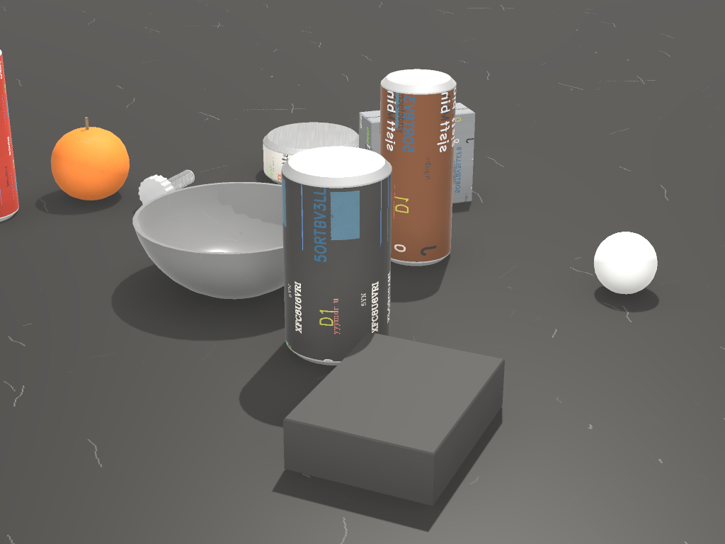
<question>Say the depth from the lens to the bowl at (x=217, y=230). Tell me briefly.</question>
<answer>Around 93.2cm.</answer>
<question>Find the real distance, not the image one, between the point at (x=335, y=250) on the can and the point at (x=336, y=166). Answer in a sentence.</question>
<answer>I get 5cm.</answer>
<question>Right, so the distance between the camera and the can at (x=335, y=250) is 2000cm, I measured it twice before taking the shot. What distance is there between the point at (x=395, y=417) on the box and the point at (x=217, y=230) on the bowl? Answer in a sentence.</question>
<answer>That's roughly 31.7cm.</answer>
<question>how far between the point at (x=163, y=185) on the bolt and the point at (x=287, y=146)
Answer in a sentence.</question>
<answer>My estimate is 11.6cm.</answer>
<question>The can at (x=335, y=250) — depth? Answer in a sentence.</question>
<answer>Roughly 74.4cm. The 2000cm figure must have the wrong number or unit.</answer>
